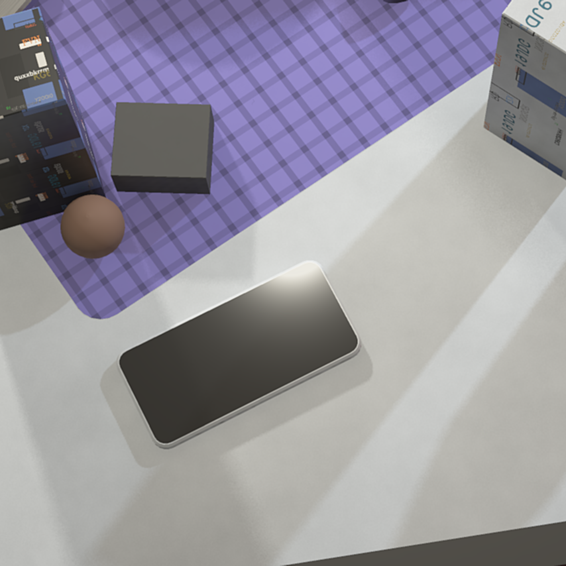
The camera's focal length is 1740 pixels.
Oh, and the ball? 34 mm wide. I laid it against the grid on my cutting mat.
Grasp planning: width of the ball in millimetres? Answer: 34 mm
